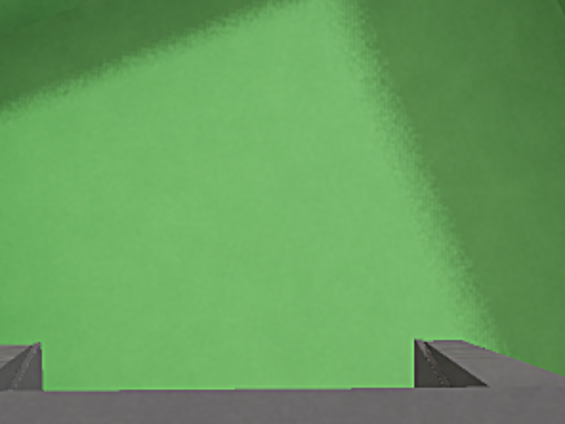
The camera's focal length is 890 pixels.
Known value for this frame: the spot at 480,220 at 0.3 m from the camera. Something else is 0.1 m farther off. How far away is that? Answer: 0.4 m
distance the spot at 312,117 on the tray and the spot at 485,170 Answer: about 0.06 m
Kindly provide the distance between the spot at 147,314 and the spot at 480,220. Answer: about 0.114 m
